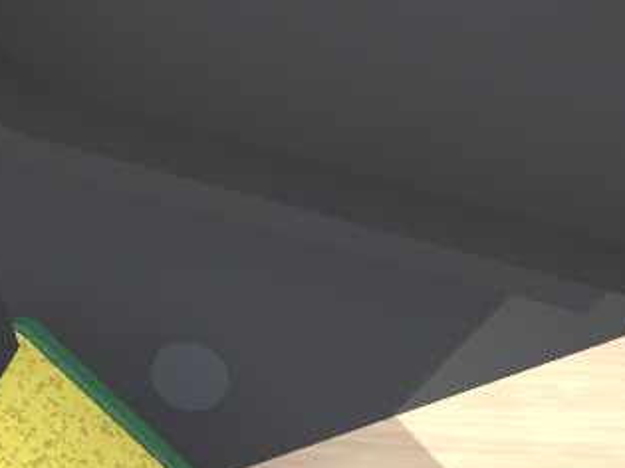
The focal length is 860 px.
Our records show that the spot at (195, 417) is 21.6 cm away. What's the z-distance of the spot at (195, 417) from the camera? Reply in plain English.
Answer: The range from the camera to the spot at (195, 417) is 21.6 cm.
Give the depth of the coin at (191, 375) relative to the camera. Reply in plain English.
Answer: The z-distance from the camera to the coin at (191, 375) is 20.9 cm.
